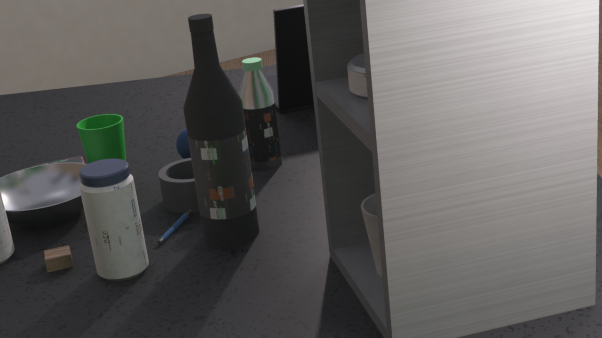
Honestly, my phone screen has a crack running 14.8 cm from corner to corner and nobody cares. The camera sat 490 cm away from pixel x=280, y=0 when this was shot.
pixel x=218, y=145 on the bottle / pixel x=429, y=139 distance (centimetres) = 39.5
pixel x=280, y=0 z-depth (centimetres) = 490
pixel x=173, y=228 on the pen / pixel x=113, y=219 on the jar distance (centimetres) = 17.2
